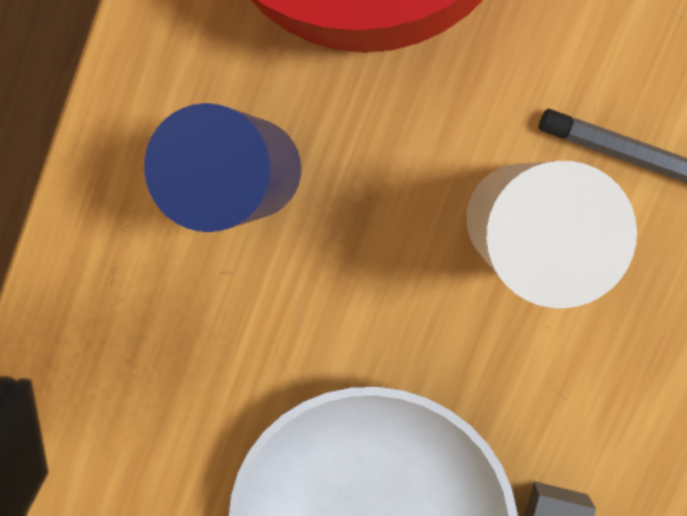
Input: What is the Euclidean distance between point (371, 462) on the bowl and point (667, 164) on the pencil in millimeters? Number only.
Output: 149
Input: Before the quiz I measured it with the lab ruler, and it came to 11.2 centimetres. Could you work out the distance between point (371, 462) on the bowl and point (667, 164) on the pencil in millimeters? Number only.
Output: 112
